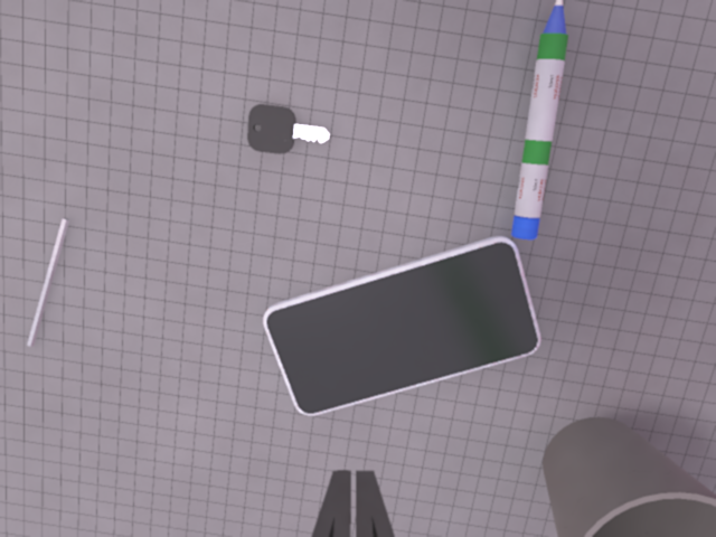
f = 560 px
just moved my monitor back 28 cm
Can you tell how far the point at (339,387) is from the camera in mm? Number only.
326
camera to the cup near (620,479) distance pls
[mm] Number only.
264
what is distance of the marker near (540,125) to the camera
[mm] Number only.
281
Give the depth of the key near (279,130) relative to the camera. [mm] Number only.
296
